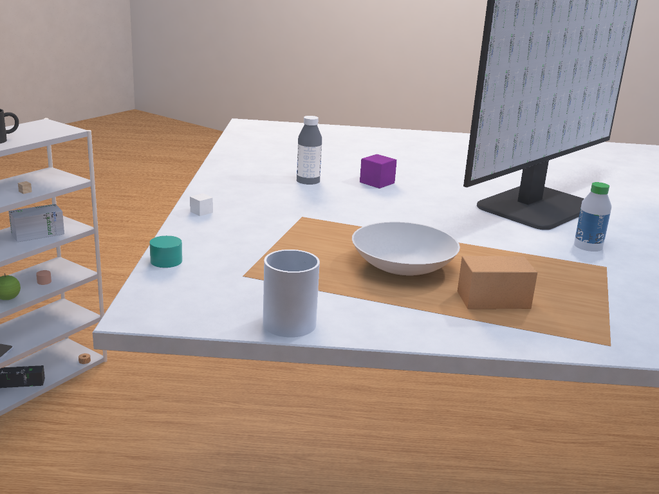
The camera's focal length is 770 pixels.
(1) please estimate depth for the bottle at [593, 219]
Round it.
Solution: 1.35 metres
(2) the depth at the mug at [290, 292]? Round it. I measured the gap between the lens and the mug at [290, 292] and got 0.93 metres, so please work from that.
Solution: 0.93 metres
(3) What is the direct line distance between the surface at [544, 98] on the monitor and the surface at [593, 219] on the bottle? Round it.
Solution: 0.24 metres
